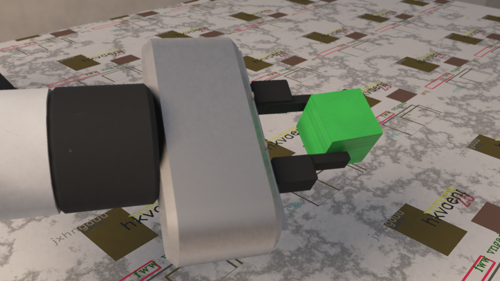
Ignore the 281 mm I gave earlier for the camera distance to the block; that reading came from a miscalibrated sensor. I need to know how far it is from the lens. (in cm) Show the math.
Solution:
True size ≈ 5.0 cm
Endpoints: (299, 133), (377, 122)
Size in pixels = √((377 − 299)² + (133 − 122)²) = 79 px
Focal length ≈ 490 px
Depth = focal length × true size ÷ size in pixels = 490 × 5.0 ÷ 79 = 31.0 cm
